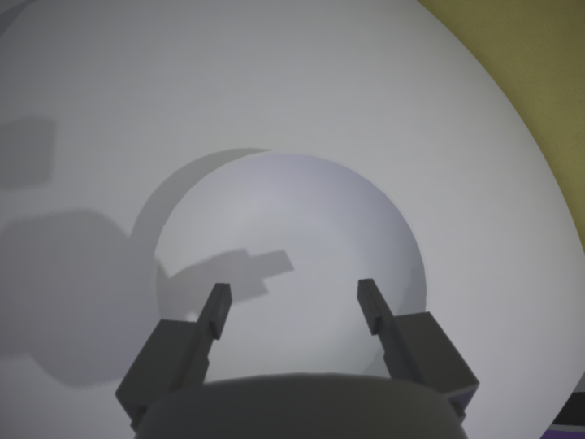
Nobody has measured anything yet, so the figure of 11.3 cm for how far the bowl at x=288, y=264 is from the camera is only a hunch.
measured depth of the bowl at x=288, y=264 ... 17.3 cm
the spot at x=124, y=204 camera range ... 16.9 cm
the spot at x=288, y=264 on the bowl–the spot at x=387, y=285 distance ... 6.7 cm
